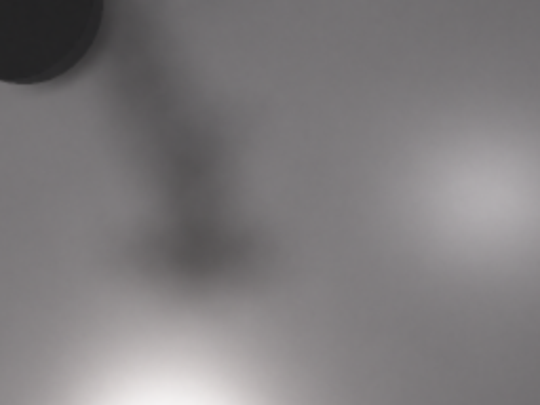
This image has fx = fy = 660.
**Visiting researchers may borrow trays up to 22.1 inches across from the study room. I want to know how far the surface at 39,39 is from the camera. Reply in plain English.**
The surface at 39,39 is at a depth of 8.1 inches.

